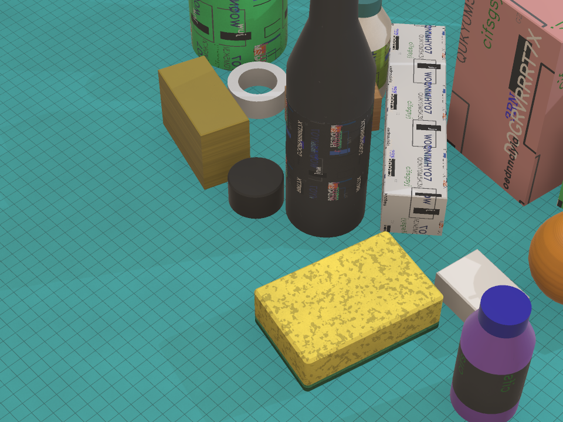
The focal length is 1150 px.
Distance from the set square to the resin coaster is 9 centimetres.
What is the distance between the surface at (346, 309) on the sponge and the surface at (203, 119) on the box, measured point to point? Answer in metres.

approx. 0.188 m

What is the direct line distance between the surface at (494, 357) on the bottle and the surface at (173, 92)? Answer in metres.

approx. 0.328 m

